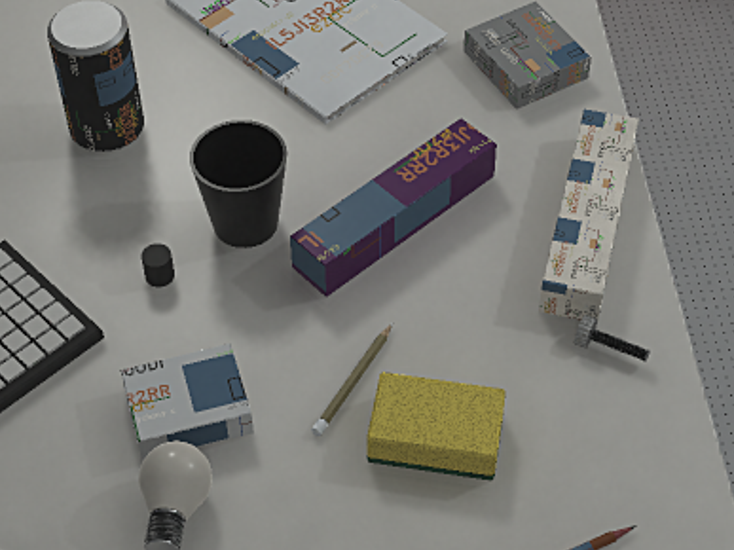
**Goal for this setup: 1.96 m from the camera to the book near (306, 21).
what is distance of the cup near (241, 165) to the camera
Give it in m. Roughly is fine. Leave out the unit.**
1.25

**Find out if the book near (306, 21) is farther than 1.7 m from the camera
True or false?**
False

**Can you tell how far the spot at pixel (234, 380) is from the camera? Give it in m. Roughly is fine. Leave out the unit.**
1.13

